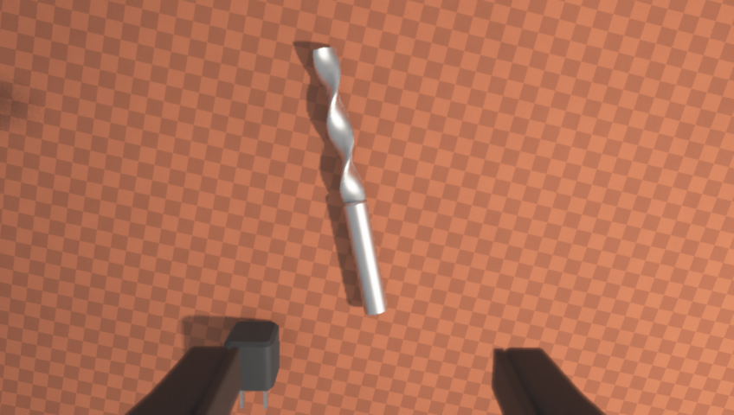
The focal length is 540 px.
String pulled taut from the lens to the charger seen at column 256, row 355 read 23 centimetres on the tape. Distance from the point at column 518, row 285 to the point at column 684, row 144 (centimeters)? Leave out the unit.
9.3
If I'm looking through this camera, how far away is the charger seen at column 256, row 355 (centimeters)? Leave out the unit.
23
